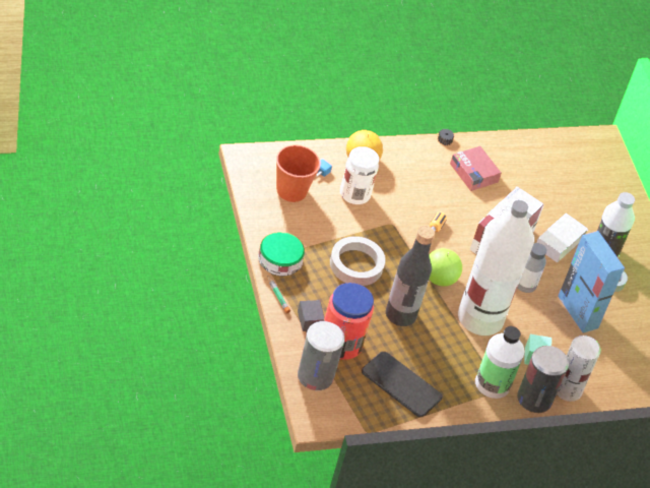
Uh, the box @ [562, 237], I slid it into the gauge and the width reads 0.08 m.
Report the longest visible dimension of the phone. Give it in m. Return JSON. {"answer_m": 0.19}
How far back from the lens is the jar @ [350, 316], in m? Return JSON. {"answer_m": 4.47}
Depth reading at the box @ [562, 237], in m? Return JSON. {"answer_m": 4.94}
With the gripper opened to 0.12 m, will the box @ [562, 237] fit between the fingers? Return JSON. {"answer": true}
